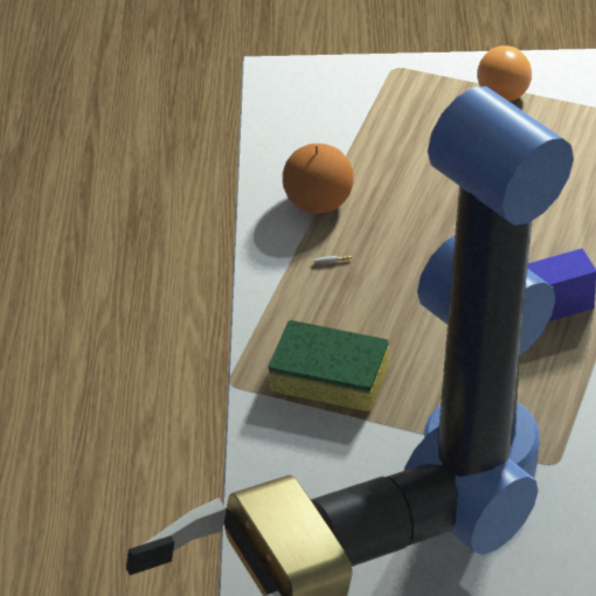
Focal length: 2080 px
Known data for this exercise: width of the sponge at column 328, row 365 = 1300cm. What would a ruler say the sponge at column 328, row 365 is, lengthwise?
10cm
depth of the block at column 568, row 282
187cm
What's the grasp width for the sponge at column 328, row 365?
Roughly 7cm. The 1300cm figure must have the wrong number or unit.
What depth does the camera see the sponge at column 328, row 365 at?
181cm
